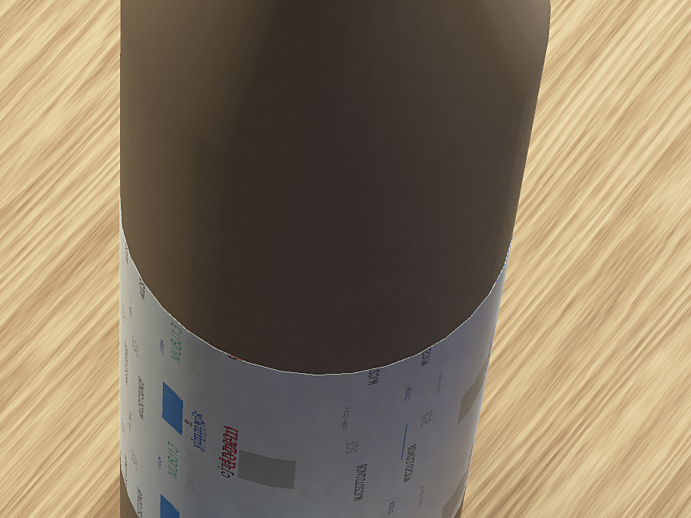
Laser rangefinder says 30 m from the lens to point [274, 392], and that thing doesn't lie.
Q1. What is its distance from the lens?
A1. It looks closer to 29.8 inches, so I'd double-check that 30 m.

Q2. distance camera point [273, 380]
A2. 29.6 inches

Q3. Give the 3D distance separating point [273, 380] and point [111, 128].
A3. 8.9 inches

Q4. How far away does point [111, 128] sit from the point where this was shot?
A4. 38 inches

